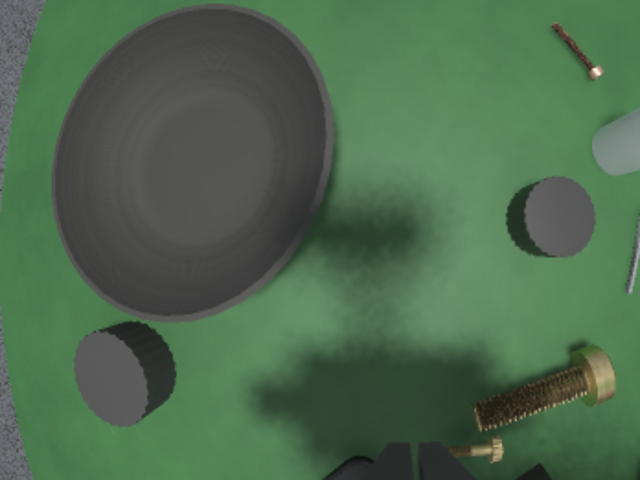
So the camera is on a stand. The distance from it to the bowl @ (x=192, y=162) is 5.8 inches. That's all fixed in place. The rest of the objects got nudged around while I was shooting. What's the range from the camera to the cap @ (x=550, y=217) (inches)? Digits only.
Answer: 4.4
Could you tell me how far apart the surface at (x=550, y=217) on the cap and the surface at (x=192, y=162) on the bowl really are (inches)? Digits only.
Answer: 5.2
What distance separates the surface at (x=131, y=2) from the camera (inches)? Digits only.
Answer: 6.3
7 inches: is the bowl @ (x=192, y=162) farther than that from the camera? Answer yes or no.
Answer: no
